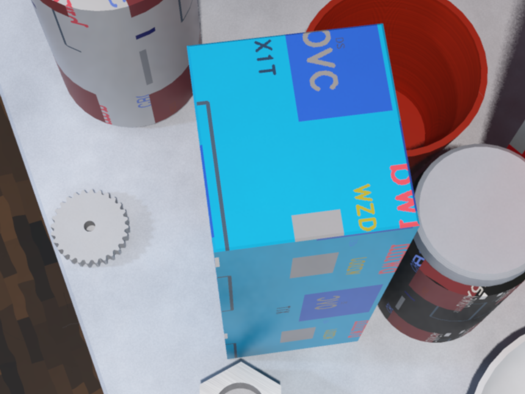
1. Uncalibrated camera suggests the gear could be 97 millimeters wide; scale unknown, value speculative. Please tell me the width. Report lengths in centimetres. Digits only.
3.8
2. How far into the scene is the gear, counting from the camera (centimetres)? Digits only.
54.3
